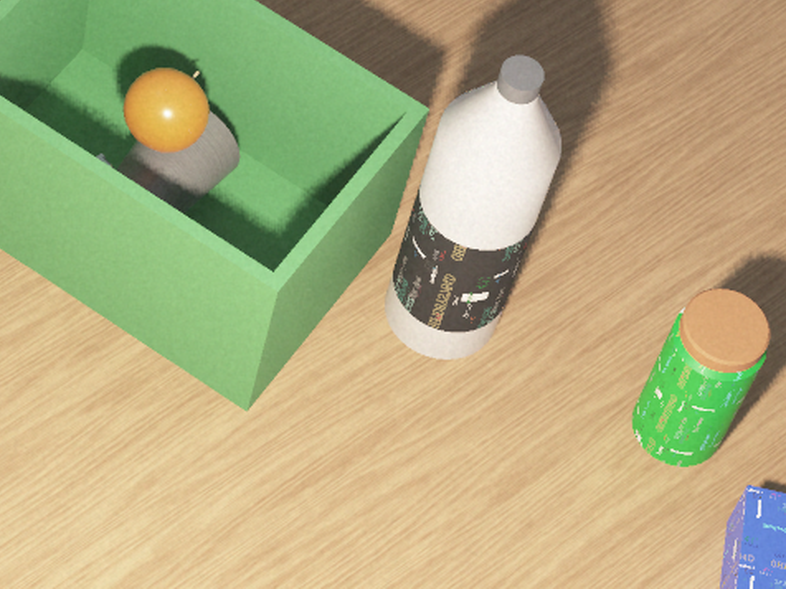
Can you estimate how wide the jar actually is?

0.07 metres

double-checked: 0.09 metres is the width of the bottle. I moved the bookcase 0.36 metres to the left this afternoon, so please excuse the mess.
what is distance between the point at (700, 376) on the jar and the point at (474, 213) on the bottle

0.21 metres

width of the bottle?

0.09 metres

